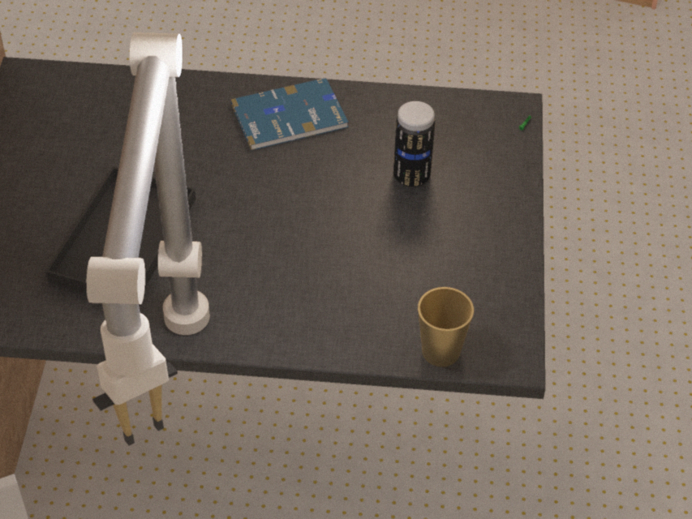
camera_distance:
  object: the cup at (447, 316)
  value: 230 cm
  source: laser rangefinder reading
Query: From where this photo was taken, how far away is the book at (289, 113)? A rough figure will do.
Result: 267 cm
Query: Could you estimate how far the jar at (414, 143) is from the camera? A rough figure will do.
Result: 247 cm
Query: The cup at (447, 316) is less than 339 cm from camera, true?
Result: yes
